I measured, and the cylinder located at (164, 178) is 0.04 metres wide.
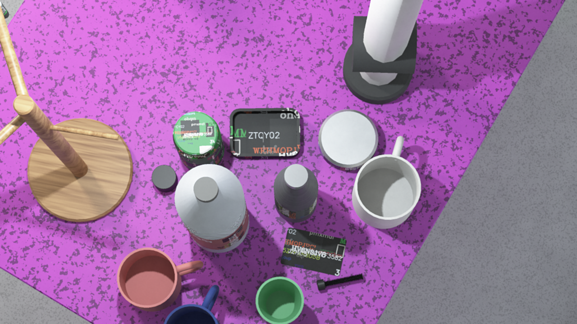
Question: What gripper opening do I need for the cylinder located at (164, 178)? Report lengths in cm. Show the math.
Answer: True size: about 4.0 cm (from the question)
So the width is 4.0 cm.
